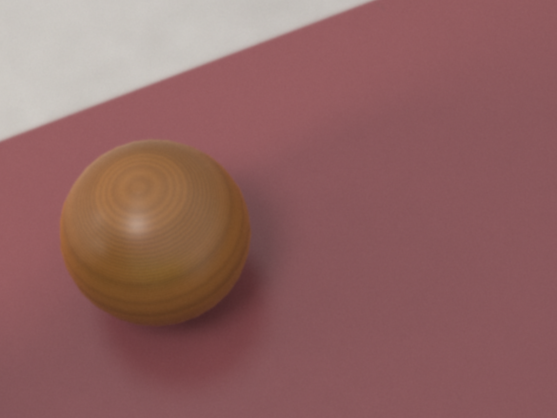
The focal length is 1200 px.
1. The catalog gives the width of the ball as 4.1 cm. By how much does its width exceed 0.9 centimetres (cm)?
3.2
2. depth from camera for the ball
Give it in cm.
25.5
